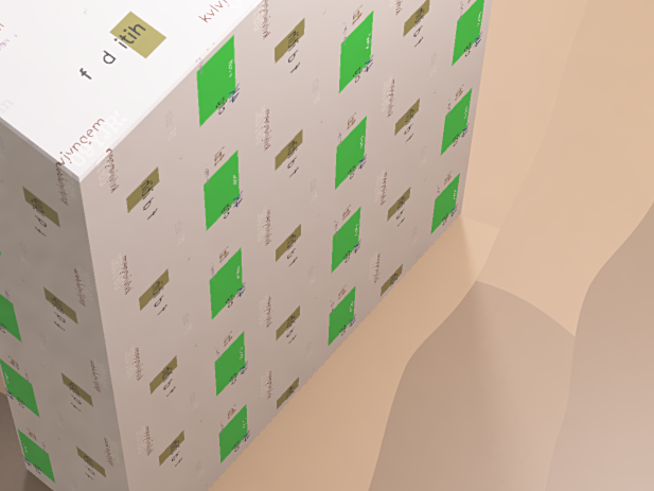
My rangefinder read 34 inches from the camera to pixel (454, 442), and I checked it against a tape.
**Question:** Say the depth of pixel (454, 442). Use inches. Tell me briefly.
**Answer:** Pixel (454, 442) has a depth from the camera of 34 inches.

